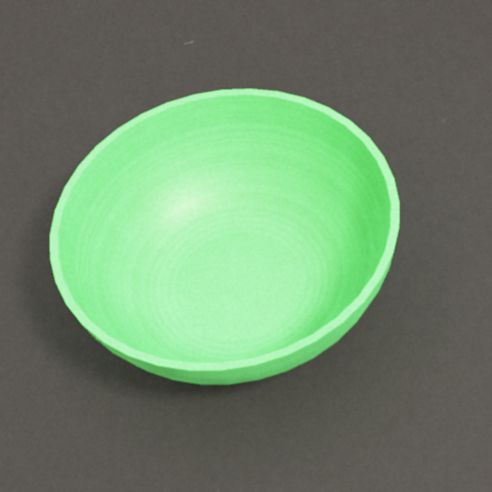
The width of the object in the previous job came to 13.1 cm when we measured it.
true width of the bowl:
13.1 cm
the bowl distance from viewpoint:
53.2 cm
